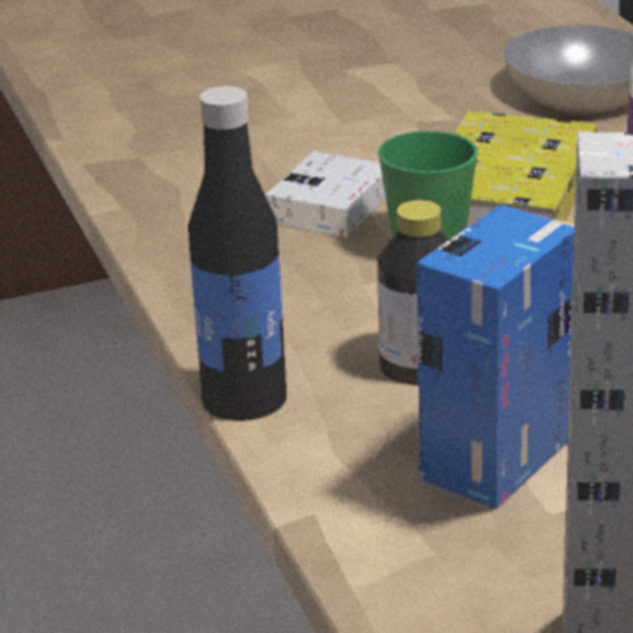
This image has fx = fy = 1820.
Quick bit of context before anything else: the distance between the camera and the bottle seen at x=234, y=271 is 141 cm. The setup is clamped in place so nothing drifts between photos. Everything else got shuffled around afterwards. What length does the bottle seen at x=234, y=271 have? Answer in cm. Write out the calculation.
Depth ~ 141.0 cm (as stated)
Endpoints: (223, 86), (245, 421)
Span in the image = sqrt((245 - 223)**2 + (421 - 86)**2) = 336 px
True span = depth * span in the image / focal length = 141.0 * 336 / 1820 = 26.0 cm
